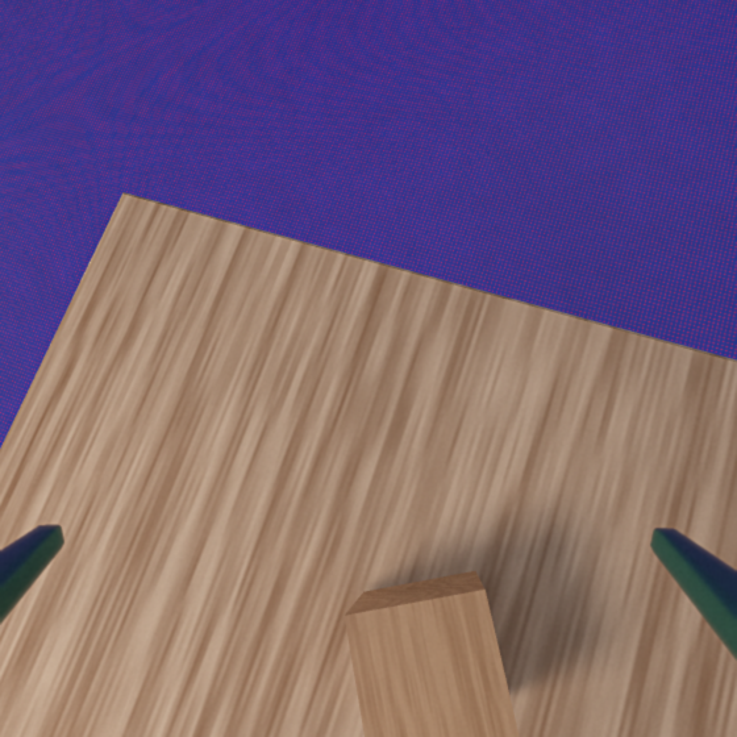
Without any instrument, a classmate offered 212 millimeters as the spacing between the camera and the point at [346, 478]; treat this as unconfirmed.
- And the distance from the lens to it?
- Roughly 243 millimeters.
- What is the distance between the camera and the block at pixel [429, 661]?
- Roughly 177 millimeters.
